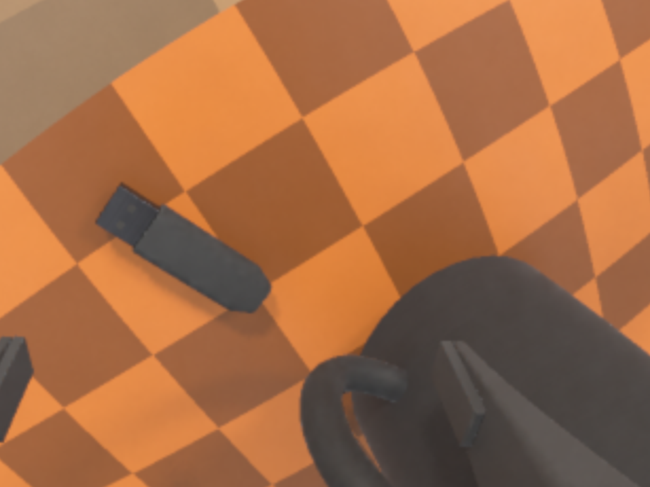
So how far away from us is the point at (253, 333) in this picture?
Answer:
157 mm.
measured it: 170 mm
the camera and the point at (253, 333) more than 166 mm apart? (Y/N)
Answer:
Y.
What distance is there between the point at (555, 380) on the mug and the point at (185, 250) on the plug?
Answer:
103 mm.
